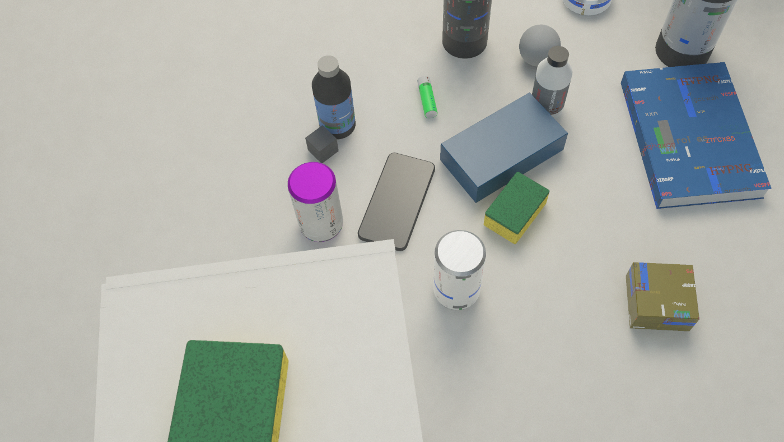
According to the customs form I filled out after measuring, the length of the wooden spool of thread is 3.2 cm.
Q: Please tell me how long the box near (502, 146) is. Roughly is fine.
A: 18 cm
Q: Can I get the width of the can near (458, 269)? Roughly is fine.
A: 6 cm
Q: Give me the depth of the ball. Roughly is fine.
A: 125 cm
